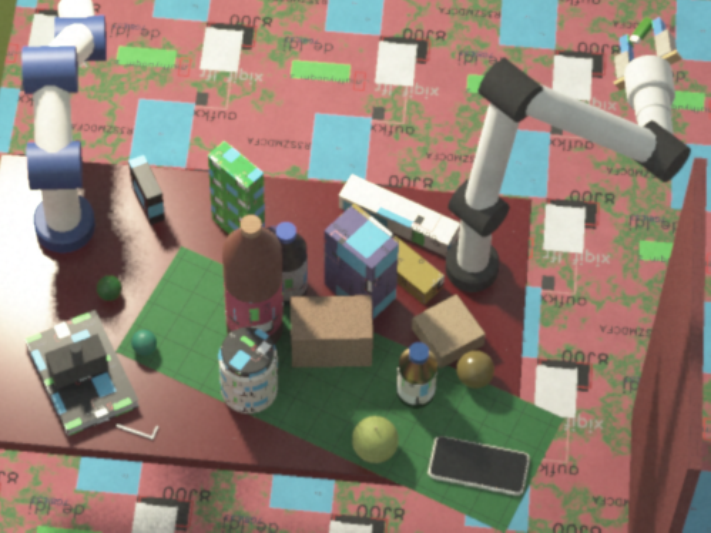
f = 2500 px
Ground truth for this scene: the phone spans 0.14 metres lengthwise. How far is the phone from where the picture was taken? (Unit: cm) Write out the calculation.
True size ≈ 14.0 cm (your figure)
Endpoints: (433, 456), (525, 475)
Size in pixels = √((525 − 433)² + (475 − 456)²) = 94 px
Distance = focal length × true size / size in pixels = 2500 × 14.0 / 94 = 372.3 cm
